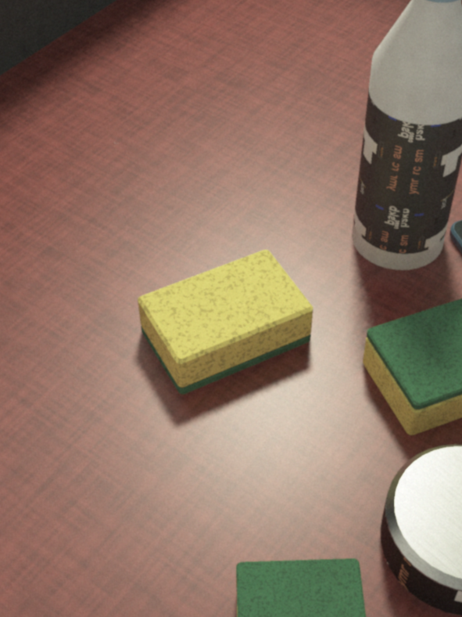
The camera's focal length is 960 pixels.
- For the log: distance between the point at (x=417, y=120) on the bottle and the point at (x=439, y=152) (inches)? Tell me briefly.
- Around 1.1 in, point to point.
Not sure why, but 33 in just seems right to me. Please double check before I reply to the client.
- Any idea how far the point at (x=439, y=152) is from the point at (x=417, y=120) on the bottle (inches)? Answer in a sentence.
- I'd say 1.1 in.
